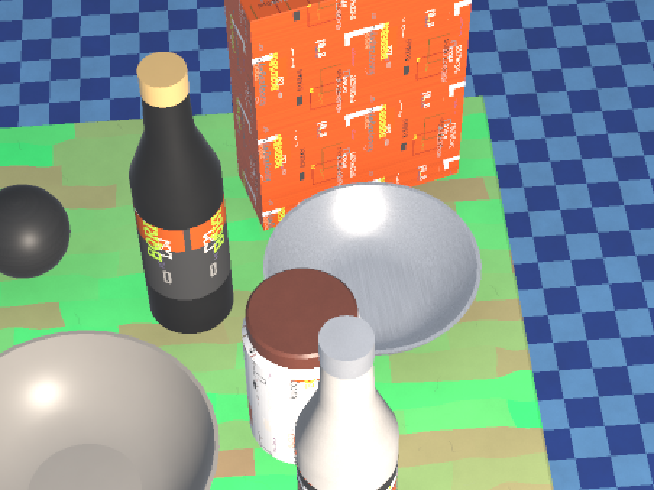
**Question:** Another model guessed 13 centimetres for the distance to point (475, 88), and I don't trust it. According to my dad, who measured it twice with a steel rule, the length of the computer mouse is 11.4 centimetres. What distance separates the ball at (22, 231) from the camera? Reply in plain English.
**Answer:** I'd estimate 116 centimetres.

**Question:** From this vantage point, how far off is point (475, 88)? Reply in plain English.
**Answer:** The camera is 226.9 centimetres from point (475, 88).

